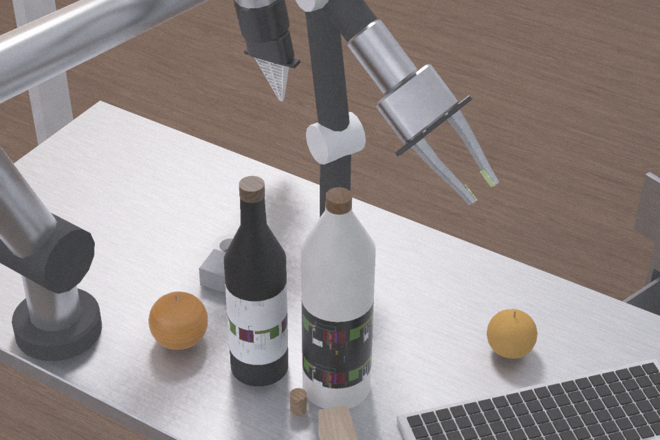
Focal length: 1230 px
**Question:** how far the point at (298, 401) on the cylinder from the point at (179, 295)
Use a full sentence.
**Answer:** As the crow flies, the point at (298, 401) on the cylinder to the point at (179, 295) is 0.22 meters.

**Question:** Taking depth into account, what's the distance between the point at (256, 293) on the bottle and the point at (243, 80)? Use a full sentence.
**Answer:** The distance from the point at (256, 293) on the bottle to the point at (243, 80) is 2.07 meters.

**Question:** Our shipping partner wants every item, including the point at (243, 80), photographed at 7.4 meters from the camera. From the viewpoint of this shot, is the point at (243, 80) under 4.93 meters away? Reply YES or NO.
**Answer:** YES

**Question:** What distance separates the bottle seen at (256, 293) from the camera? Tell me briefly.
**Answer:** The depth of the bottle seen at (256, 293) is 1.48 meters.

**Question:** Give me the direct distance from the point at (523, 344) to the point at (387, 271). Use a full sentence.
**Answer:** A straight line from the point at (523, 344) to the point at (387, 271) would be 0.25 meters long.

